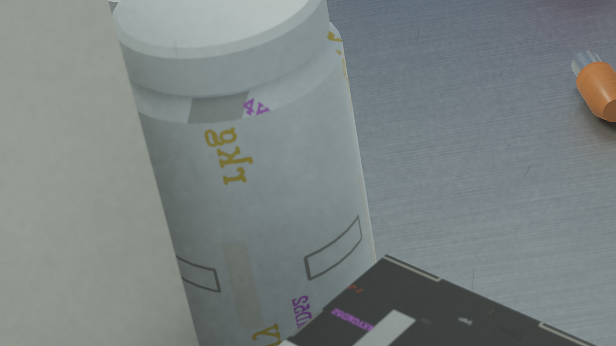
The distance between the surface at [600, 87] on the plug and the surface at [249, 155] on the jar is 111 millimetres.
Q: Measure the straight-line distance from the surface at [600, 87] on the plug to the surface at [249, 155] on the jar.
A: 111 millimetres
